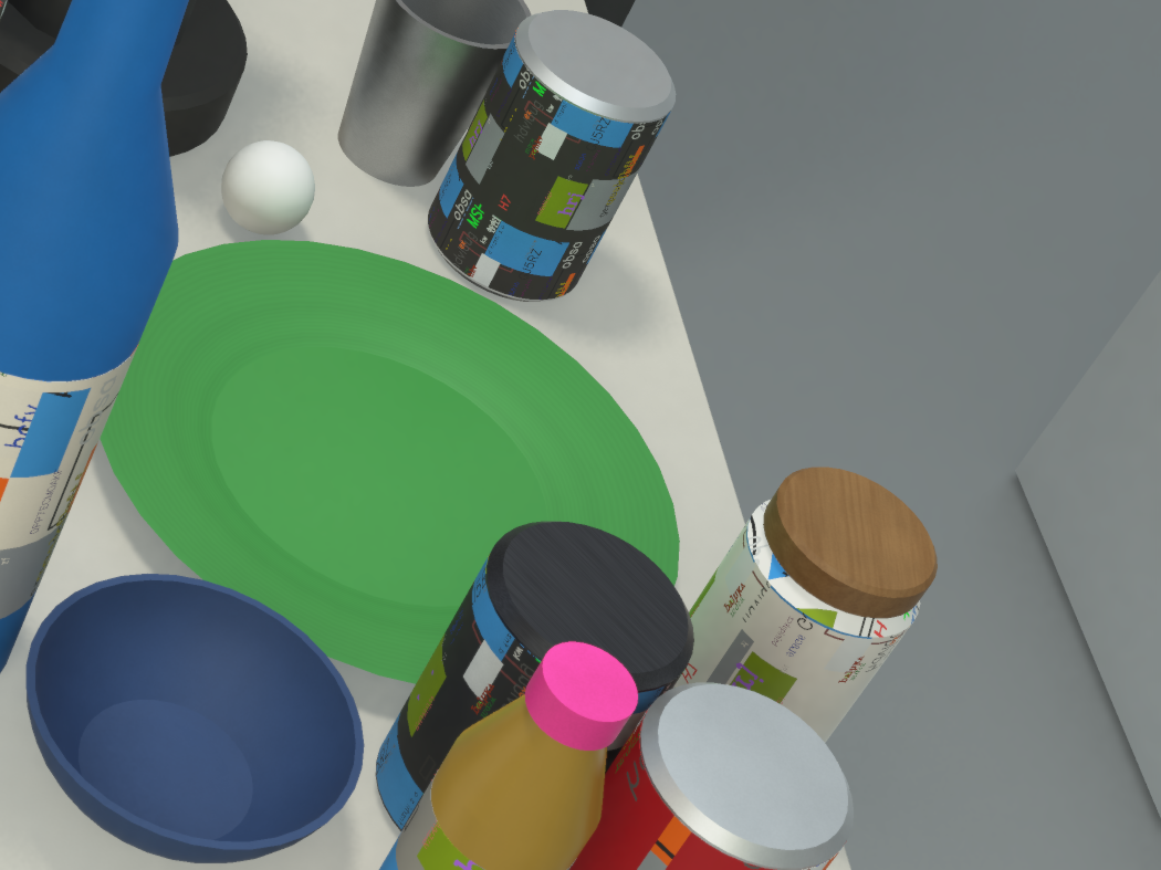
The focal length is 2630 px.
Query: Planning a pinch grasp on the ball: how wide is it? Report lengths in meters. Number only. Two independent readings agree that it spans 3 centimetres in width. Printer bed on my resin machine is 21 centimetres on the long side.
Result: 0.03
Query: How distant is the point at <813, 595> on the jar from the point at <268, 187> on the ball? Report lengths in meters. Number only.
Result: 0.236
